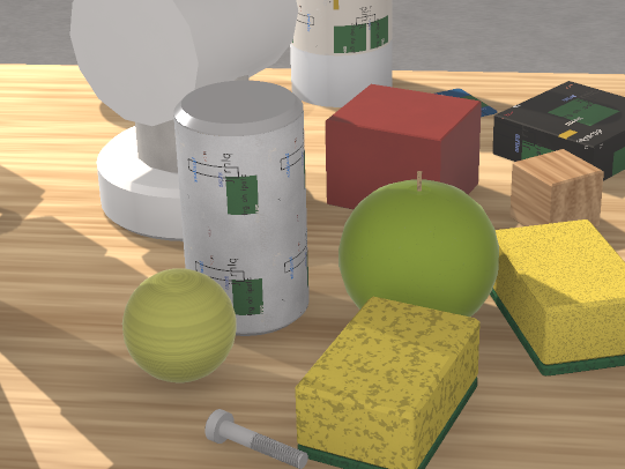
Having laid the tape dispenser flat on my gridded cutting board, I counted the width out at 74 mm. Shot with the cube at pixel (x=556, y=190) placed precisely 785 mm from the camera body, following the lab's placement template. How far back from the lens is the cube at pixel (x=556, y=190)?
Using the given value, 785 mm.
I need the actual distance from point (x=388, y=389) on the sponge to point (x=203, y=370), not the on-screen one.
105 mm
